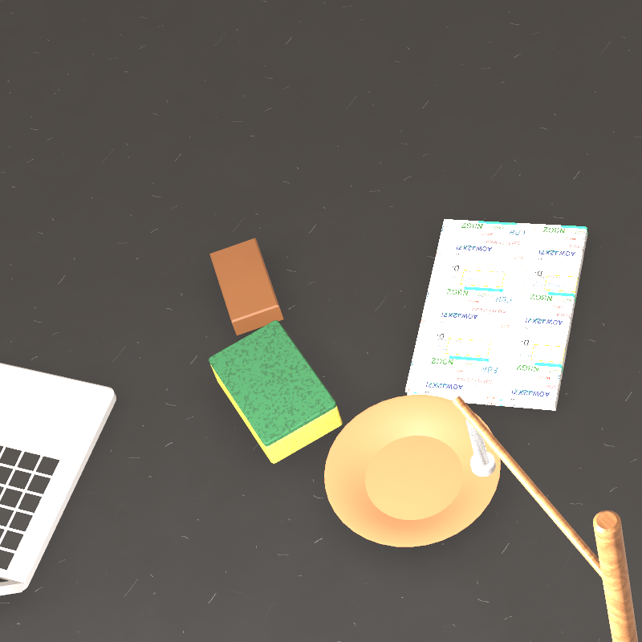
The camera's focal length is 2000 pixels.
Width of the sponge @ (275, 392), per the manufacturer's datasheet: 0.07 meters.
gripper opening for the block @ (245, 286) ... 0.04 meters
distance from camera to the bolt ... 1.19 meters
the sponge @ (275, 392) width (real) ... 0.07 meters
